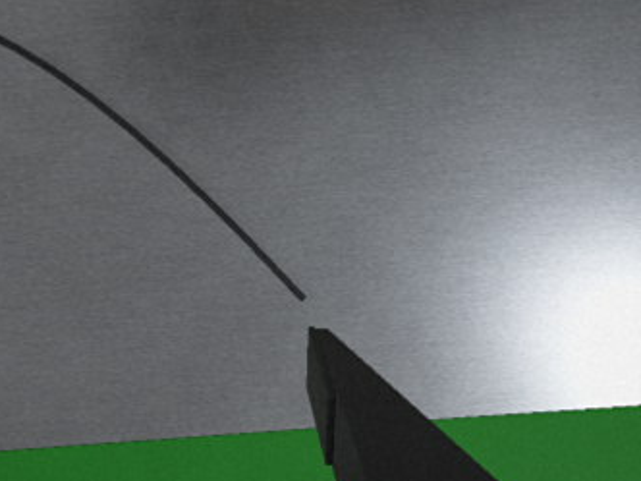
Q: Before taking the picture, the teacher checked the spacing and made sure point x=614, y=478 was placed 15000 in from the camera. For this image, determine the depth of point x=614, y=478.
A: Roughly 61.6 in. The 15000 in figure must have the wrong number or unit.
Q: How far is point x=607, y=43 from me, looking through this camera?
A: About 18.1 in.
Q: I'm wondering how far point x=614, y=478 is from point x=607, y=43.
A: About 49.3 in.
